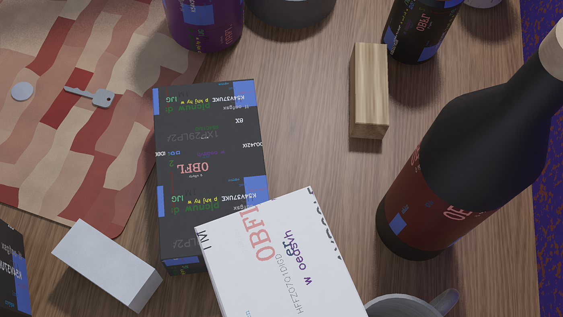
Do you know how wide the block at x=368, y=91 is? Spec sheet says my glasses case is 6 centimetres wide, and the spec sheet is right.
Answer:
3.9 centimetres
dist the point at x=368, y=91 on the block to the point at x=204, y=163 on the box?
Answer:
18.8 centimetres
